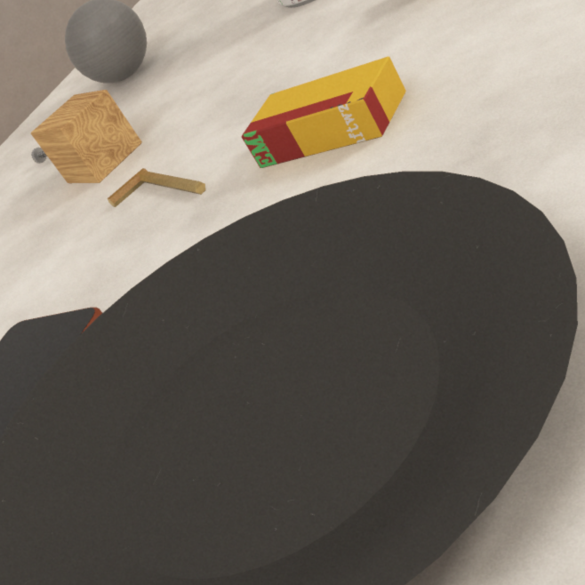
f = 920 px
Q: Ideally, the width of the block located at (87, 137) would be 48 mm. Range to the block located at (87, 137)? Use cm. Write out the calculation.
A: Actual size ≈ 5.8 cm
Opposite edges: (53, 163), (121, 113)
Size in pixels = sqrt((121 - 53)^2 + (163 - 113)^2) = 84 px
Depth = focal length * actual size / size in pixels = 920 * 5.8 / 84 = 63.5 cm
